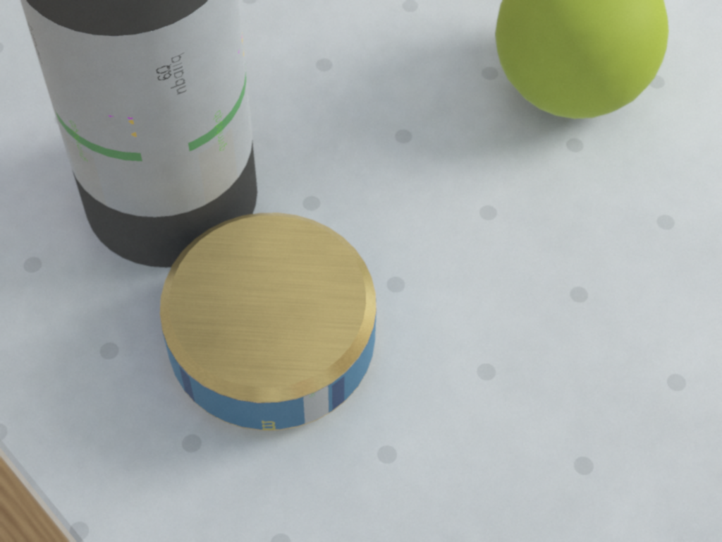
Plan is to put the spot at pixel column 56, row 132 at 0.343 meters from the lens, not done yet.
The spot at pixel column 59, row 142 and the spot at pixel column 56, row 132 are 0.006 meters apart.
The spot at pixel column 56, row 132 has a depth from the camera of 0.614 meters.
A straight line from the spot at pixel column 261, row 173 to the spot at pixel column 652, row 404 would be 0.197 meters long.
